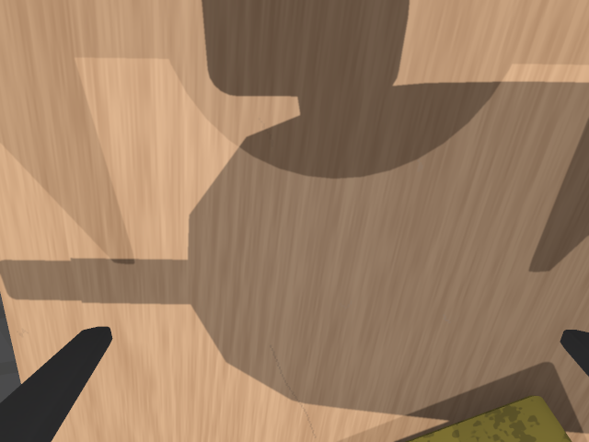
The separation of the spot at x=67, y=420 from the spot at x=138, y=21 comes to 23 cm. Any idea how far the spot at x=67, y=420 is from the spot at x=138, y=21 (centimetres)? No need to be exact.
23 cm
